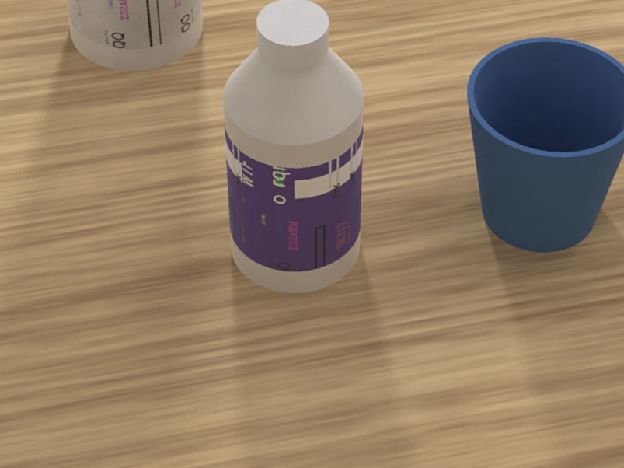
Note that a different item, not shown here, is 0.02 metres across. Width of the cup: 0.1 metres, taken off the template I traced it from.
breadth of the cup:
0.1 metres
